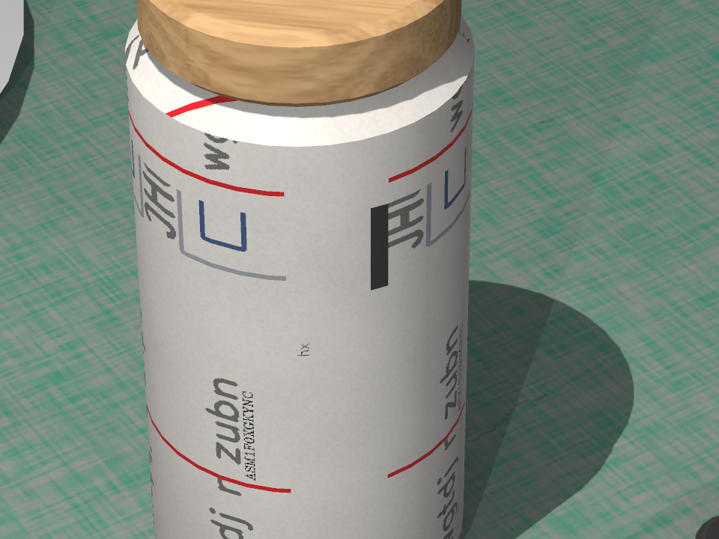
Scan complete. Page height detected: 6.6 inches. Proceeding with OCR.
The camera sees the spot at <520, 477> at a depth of 23.5 inches.
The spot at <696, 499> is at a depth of 23.3 inches.
